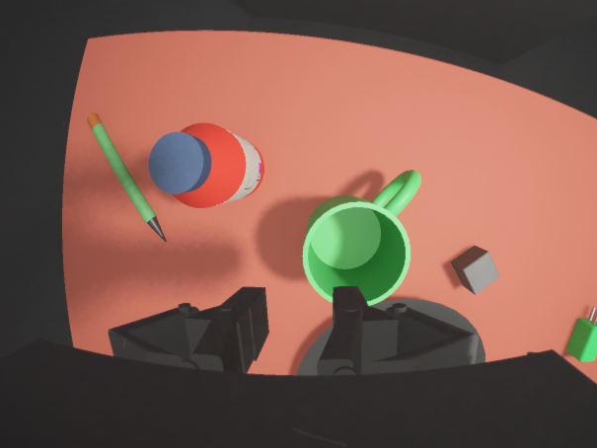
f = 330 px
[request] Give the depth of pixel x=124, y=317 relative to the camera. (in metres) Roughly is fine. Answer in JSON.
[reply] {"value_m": 0.29}
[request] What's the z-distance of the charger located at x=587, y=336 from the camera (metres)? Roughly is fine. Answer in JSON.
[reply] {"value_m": 0.24}
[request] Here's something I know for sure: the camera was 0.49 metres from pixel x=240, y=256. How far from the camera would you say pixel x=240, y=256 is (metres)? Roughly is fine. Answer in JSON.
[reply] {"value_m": 0.49}
